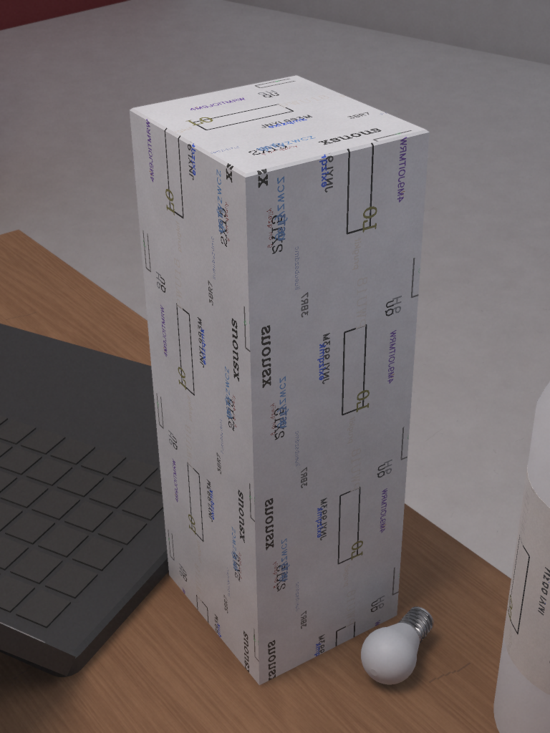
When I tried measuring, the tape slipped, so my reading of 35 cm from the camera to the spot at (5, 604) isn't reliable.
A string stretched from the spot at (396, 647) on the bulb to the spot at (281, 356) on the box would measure 13.5 cm.
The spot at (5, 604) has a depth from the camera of 44 cm.
